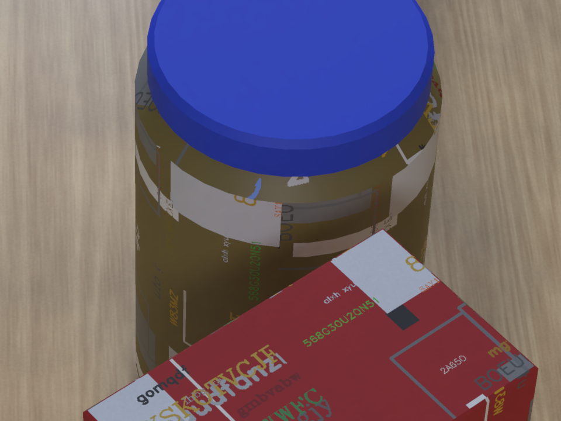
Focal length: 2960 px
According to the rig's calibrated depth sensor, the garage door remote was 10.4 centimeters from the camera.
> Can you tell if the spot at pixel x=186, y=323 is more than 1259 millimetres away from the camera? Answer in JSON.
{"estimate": false}
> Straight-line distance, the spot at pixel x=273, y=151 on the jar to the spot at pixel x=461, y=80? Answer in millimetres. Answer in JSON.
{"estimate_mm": 232}
